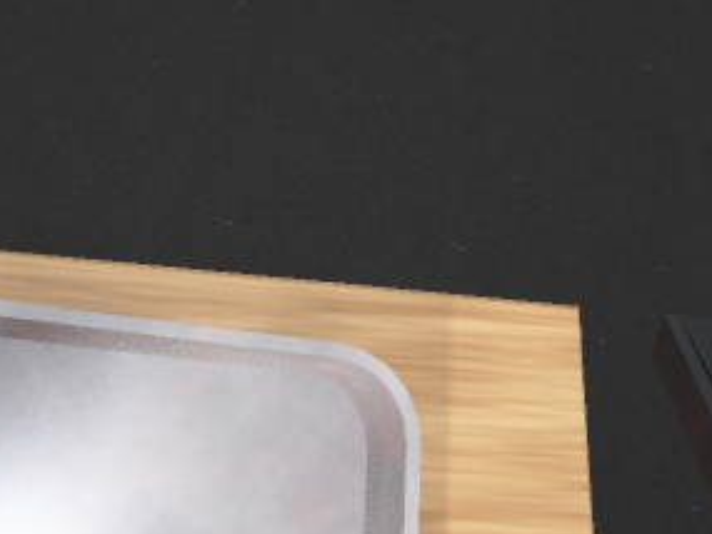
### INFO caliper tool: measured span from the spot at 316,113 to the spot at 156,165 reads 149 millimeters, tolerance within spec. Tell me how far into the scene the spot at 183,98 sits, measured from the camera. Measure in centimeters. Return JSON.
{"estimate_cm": 80.8}

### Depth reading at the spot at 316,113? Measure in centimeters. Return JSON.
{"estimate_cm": 84.2}

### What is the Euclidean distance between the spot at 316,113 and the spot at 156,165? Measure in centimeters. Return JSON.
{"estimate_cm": 14.9}

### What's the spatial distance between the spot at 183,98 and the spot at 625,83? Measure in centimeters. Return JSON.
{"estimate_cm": 43.1}

